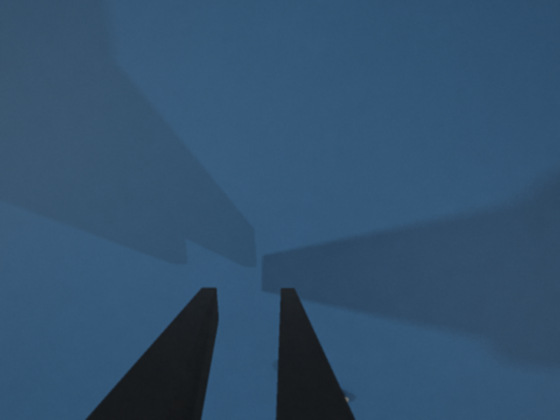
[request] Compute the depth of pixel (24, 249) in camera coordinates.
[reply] 13cm
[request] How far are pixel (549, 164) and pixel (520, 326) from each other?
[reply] 5cm
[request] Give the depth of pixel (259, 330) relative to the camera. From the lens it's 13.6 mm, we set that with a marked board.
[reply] About 13.6cm, going by the photo. Is 13.6 mm a typo?
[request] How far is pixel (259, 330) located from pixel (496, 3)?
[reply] 10.8cm
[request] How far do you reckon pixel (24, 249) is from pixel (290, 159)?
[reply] 8.4cm
